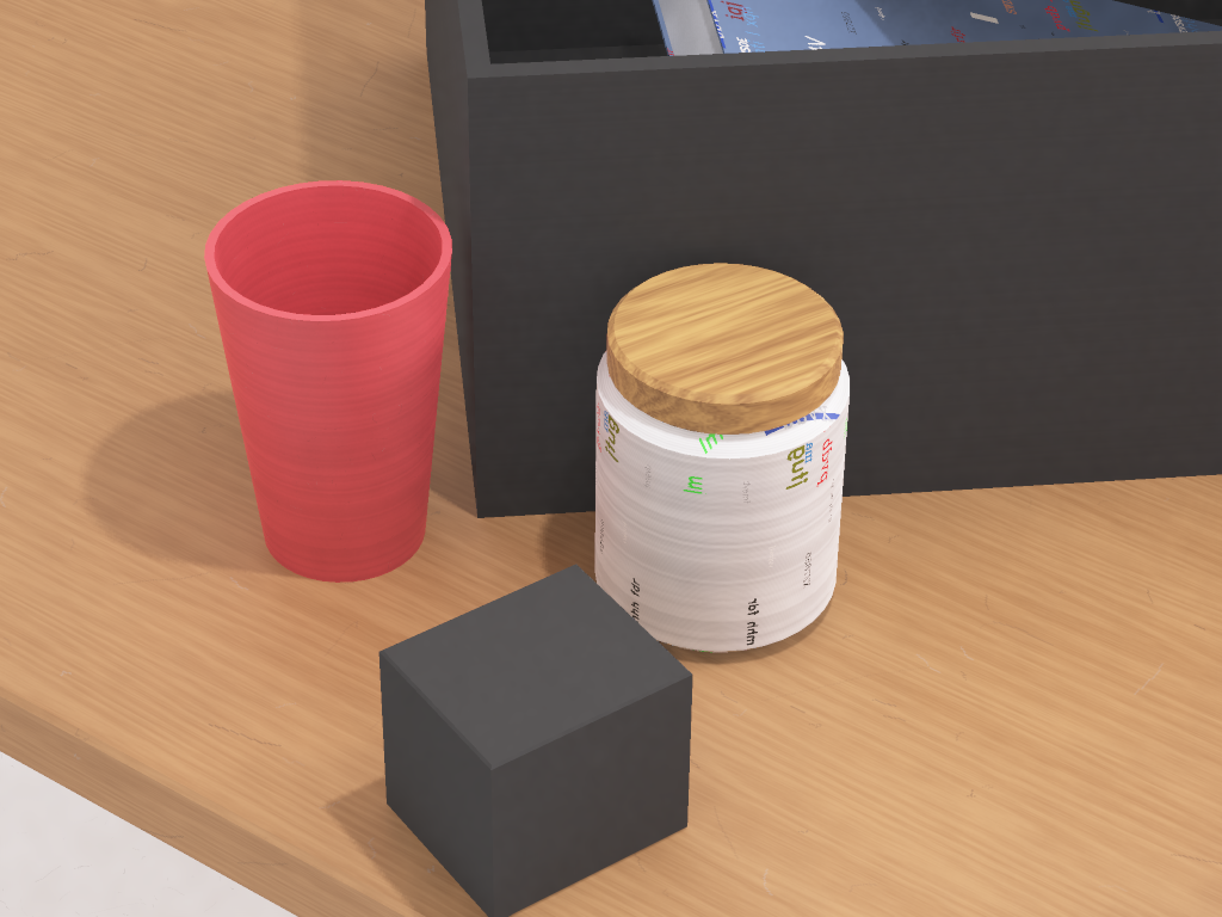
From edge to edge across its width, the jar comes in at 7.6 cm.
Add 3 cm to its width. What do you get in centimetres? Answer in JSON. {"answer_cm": 10.6}
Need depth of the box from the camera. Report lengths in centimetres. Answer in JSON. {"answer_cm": 84.2}
